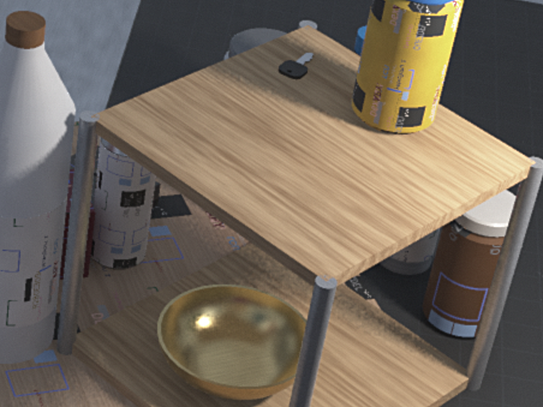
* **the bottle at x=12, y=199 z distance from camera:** 137 centimetres
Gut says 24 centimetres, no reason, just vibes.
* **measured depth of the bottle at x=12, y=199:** 137 centimetres
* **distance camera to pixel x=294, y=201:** 130 centimetres
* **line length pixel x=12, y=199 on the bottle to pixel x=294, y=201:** 23 centimetres
